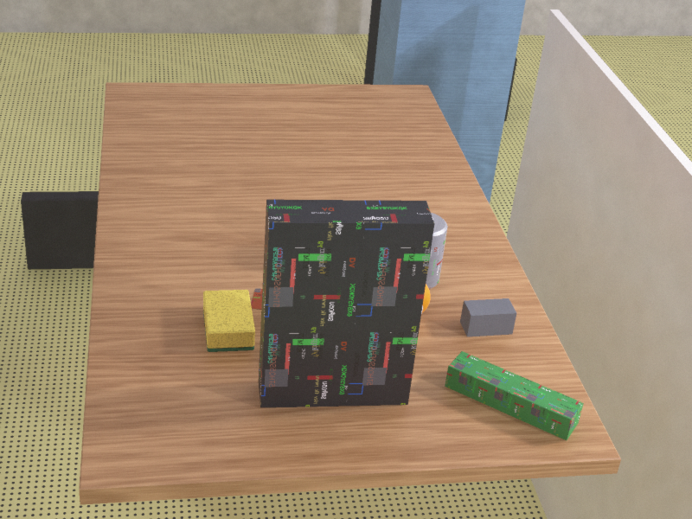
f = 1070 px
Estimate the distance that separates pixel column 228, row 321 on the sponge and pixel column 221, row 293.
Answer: Just about 0.2 ft.
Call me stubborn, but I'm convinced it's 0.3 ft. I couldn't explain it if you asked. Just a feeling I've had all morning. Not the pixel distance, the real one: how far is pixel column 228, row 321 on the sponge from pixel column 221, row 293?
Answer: roughly 0.2 ft
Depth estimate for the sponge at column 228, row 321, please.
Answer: I'd estimate 5.1 ft.
